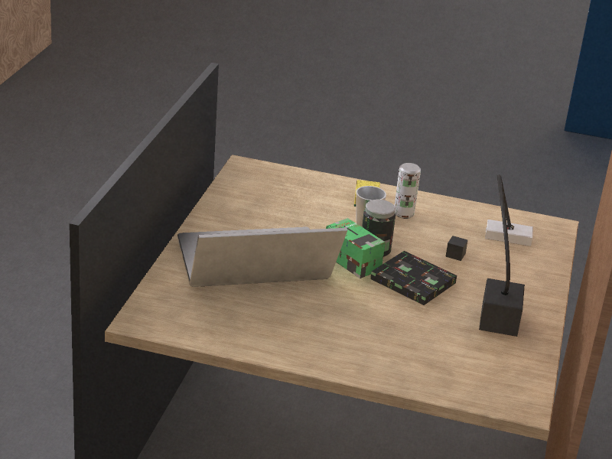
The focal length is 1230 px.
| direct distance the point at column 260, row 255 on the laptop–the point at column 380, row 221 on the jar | 1 foot |
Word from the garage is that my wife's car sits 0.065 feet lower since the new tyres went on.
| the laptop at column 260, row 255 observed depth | 9 feet |
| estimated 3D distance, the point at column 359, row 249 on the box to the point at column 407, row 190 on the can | 1 foot |
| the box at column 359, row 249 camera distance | 9 feet |
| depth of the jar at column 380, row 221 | 9 feet |
